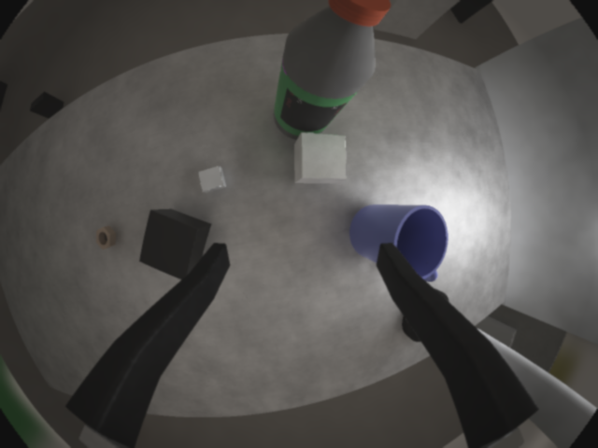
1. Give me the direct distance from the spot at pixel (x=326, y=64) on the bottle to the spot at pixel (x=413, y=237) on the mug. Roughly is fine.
8 inches.
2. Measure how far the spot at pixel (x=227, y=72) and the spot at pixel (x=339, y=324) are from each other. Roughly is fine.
14 inches.
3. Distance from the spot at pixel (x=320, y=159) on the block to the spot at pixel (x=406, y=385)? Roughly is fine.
72 inches.
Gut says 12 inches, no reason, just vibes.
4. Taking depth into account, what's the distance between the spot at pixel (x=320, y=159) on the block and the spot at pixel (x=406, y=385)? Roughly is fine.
72 inches.
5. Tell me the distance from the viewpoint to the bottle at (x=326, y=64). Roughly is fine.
4 inches.
